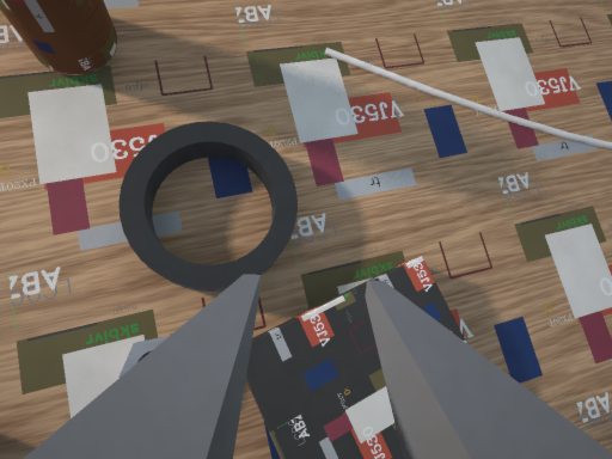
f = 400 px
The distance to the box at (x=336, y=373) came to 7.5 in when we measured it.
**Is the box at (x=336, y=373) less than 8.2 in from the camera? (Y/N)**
Y

